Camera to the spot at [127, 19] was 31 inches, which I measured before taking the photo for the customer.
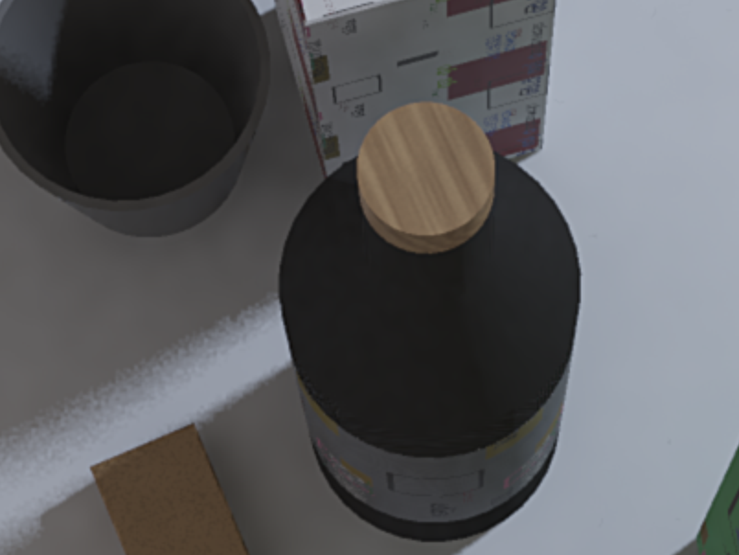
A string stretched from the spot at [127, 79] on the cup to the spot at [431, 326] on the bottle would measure 8 inches.
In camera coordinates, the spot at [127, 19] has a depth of 31 inches.
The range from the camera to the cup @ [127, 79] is 32 inches.
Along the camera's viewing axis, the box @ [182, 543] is 30 inches out.
